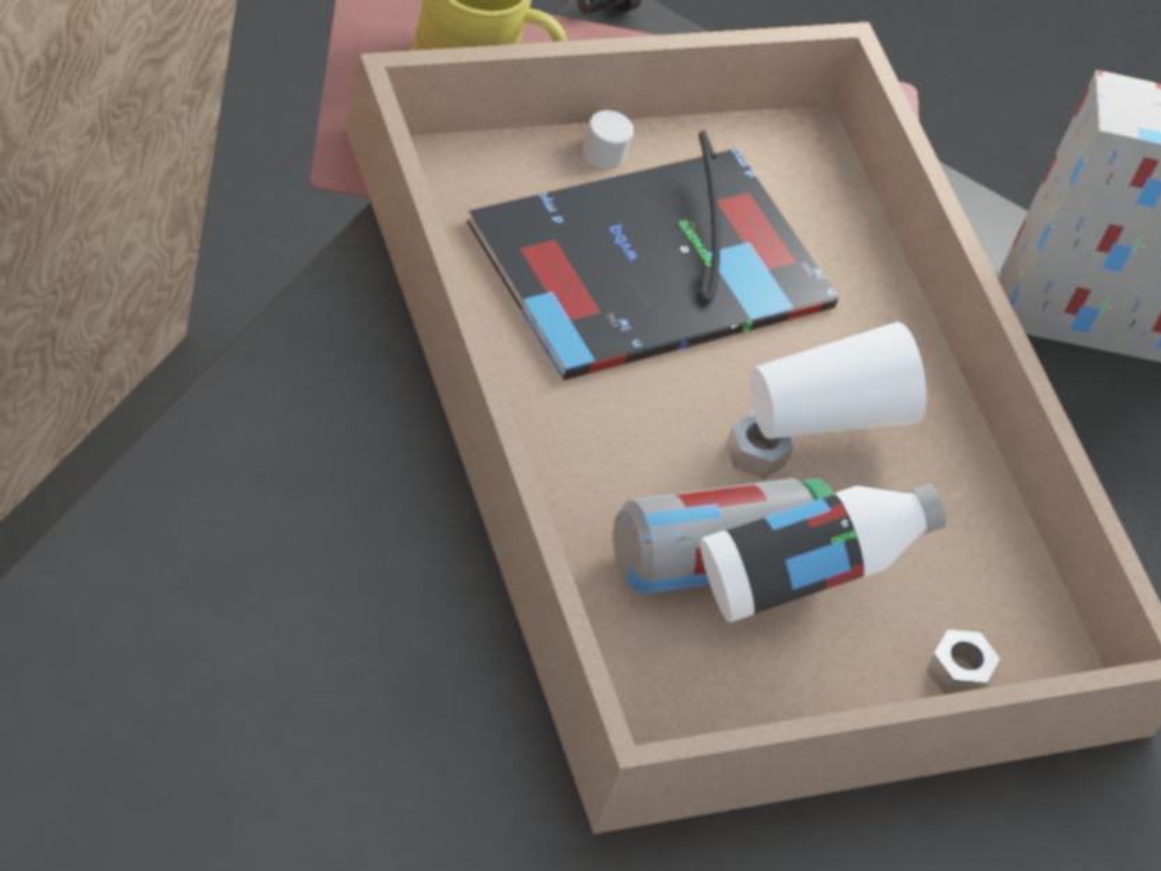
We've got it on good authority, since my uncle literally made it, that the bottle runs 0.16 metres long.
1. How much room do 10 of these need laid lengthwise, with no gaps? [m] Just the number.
1.6
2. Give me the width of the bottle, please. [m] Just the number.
0.06
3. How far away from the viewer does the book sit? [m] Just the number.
2.05
